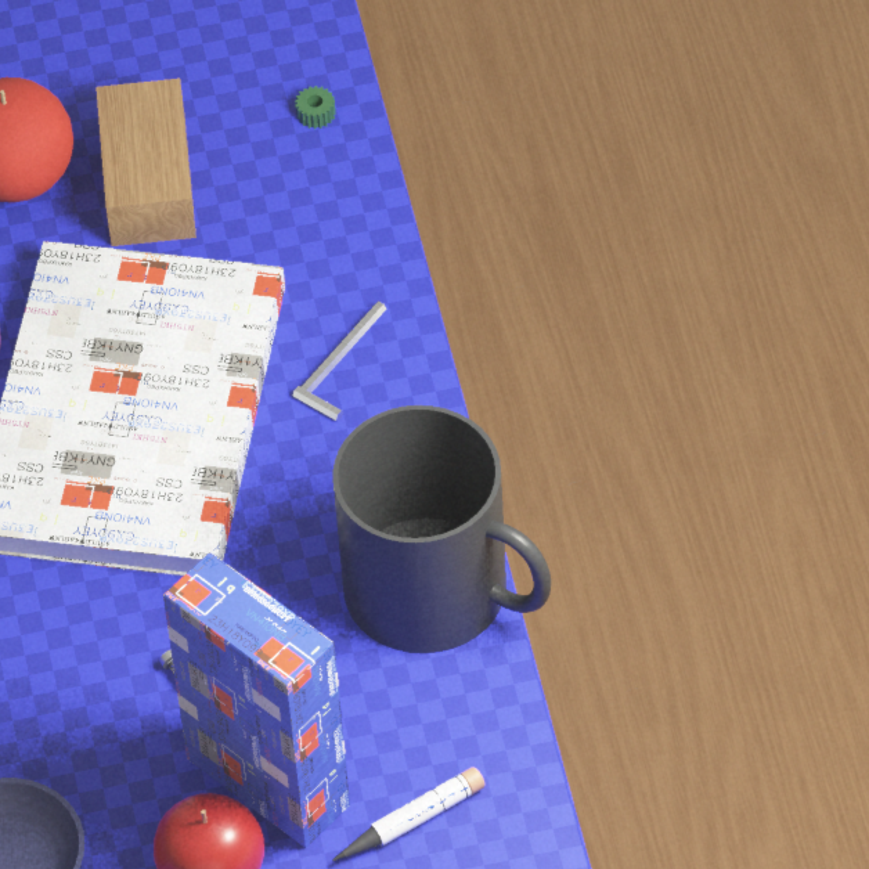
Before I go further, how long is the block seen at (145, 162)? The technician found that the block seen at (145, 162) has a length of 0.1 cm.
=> That 0.1 cm doesn't fit this picture. I'd estimate 0.1 m.
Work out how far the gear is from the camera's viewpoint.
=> About 3.1 m from the camera.
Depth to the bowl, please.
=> 2.81 m or so.
